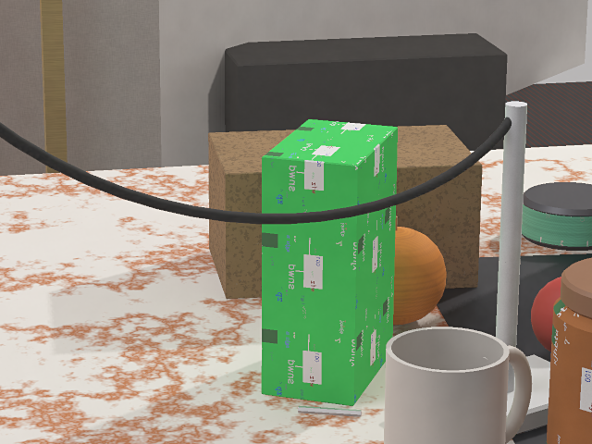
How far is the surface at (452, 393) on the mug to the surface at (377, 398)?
19.5 cm
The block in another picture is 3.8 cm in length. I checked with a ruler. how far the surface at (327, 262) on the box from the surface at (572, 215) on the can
37.4 cm
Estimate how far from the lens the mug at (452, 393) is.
101.9 cm
